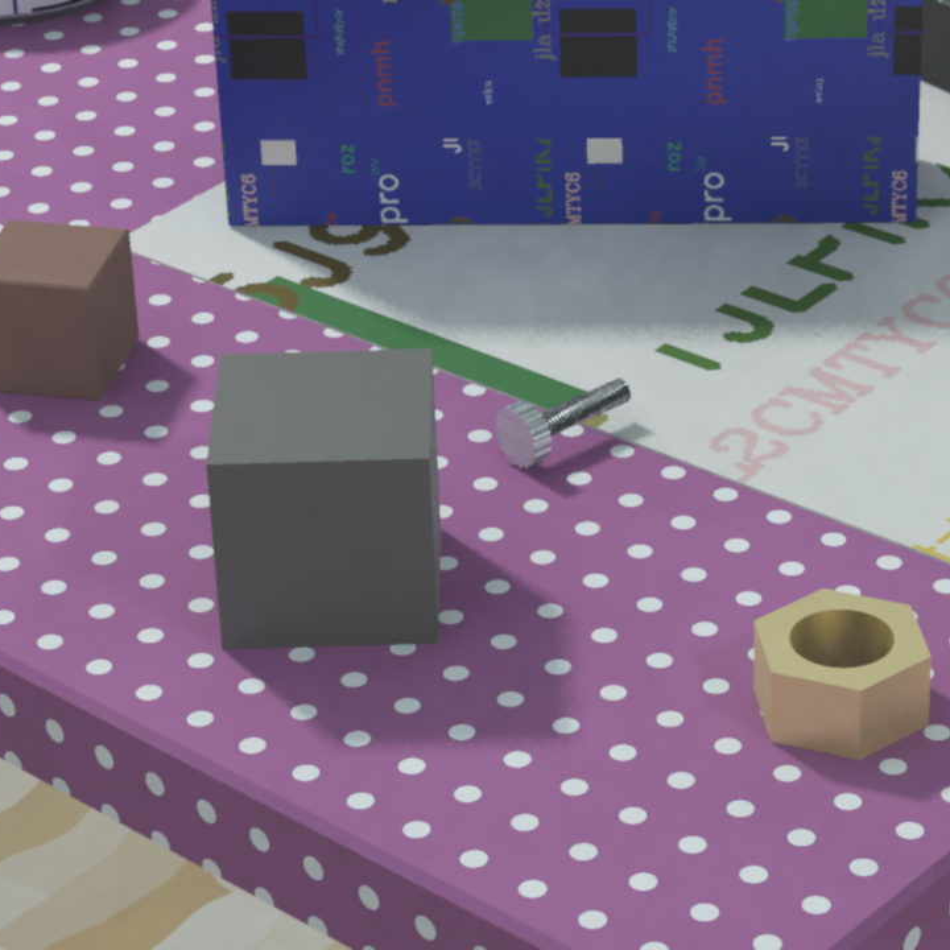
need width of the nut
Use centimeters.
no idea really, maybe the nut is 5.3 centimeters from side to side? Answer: ~3.5 centimeters
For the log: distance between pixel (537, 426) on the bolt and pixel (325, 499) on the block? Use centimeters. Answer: ~8.2 centimeters
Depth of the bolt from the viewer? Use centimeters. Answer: ~83.1 centimeters
